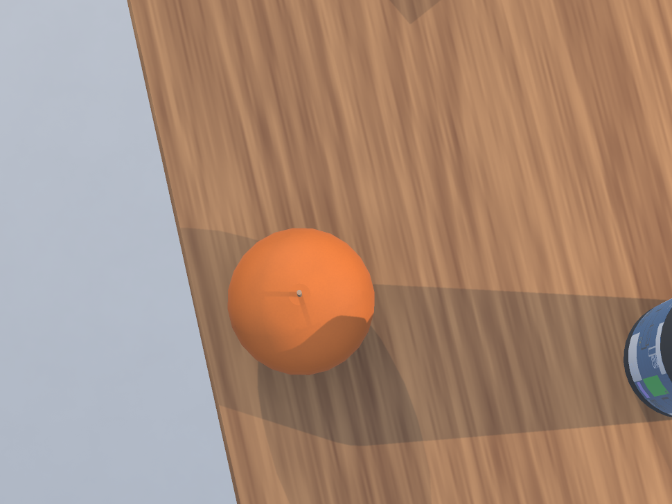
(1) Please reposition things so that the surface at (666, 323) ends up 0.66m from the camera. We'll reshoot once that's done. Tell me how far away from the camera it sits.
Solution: 0.773m
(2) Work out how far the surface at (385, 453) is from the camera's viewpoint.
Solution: 0.875m
